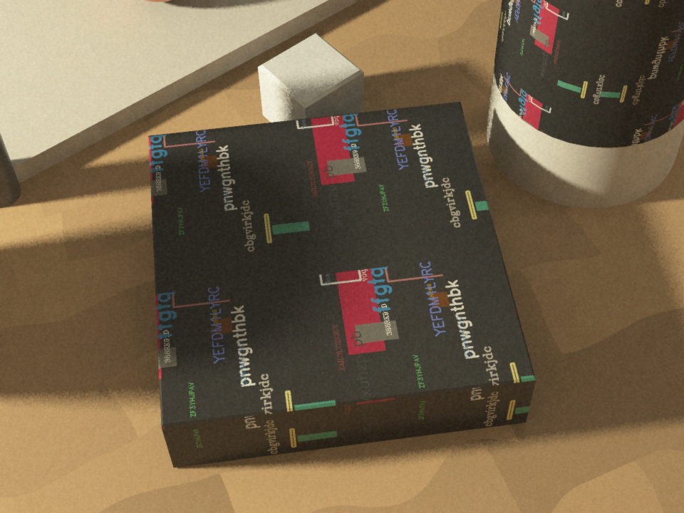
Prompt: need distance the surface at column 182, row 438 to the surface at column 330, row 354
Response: 62 millimetres

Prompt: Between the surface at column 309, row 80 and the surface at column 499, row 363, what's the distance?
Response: 165 millimetres

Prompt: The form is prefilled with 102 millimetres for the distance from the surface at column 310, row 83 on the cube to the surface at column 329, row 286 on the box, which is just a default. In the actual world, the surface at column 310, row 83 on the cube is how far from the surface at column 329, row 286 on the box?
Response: 111 millimetres

